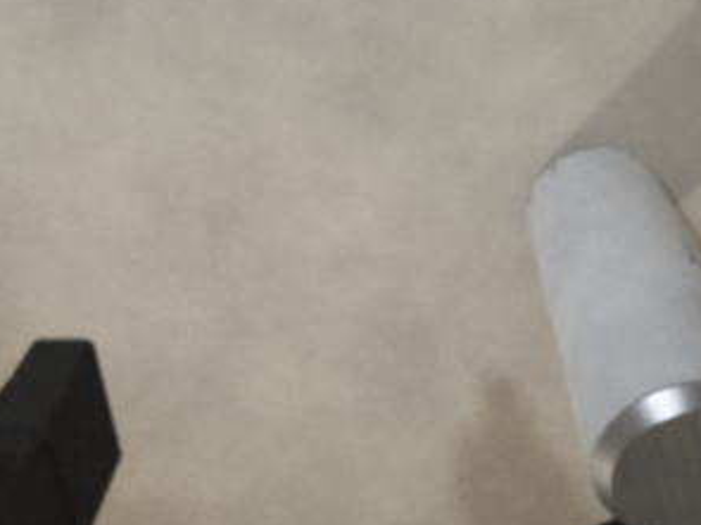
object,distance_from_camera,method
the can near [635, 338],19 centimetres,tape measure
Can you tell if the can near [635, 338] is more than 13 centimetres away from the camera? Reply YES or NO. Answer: YES
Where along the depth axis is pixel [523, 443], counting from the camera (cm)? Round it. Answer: 36 centimetres
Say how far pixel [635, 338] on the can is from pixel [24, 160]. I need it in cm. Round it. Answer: 23 centimetres
